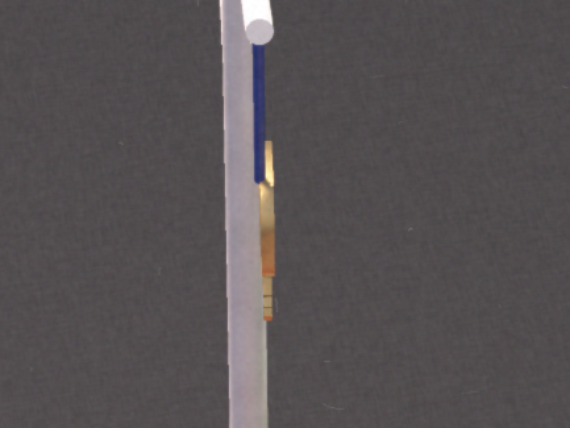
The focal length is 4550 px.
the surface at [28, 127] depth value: 2742 millimeters.
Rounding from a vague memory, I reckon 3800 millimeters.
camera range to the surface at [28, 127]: 2742 millimeters.
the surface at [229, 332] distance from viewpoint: 1213 millimeters.
